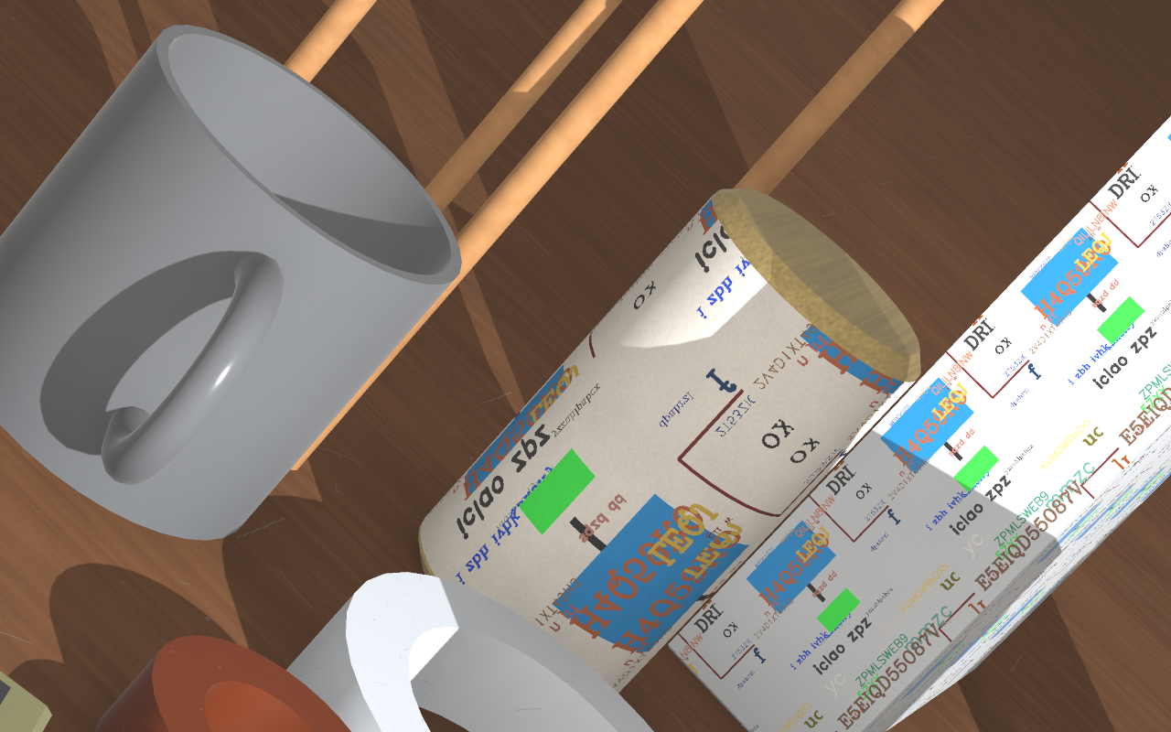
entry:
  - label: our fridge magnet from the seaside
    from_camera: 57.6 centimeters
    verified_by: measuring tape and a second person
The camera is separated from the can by 61.7 centimeters.
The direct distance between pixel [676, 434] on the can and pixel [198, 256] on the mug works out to 12.9 centimeters.
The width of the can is 6.5 centimeters.
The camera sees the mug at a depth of 54.6 centimeters.
